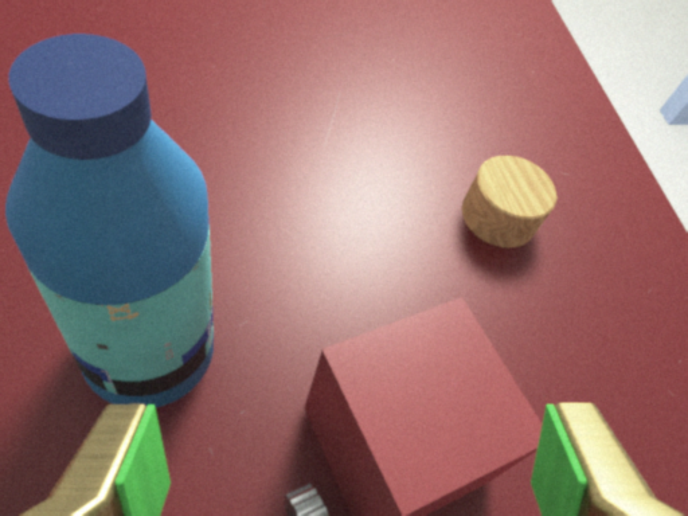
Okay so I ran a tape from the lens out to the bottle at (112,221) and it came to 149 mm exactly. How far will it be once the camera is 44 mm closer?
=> 105 mm.
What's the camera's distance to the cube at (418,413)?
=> Roughly 194 mm.
